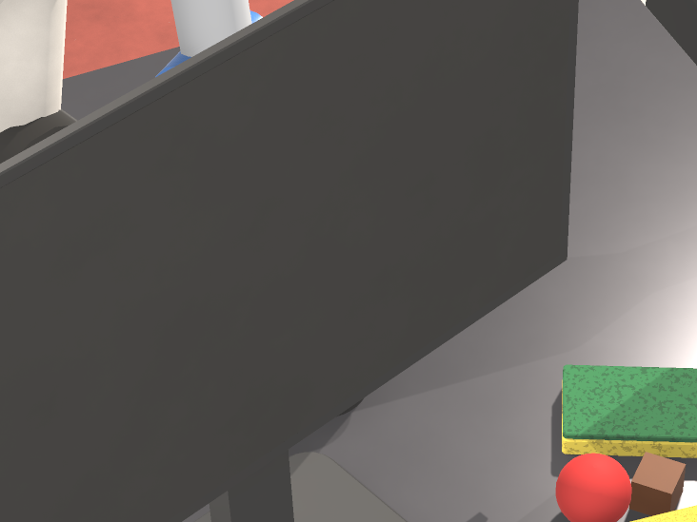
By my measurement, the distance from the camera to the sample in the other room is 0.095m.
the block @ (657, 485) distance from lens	1.7m.
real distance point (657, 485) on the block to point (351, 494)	0.2m.
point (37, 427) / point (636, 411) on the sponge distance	0.6m.
